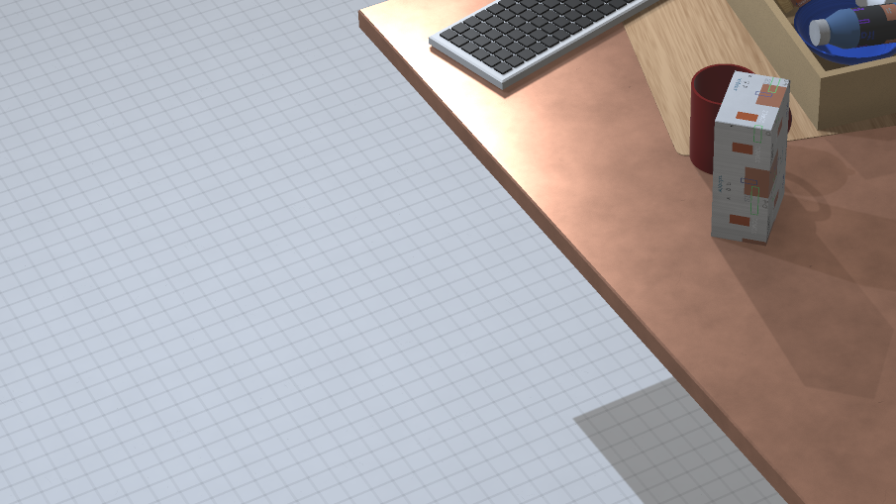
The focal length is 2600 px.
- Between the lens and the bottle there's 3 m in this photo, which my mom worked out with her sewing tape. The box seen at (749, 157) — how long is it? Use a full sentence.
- Along its longest axis, the box seen at (749, 157) measures 0.18 m.
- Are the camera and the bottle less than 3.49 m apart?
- yep
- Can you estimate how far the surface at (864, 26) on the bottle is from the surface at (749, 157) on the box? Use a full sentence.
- Measured in 3D, the distance from the surface at (749, 157) on the box to the surface at (864, 26) on the bottle is 0.33 m.
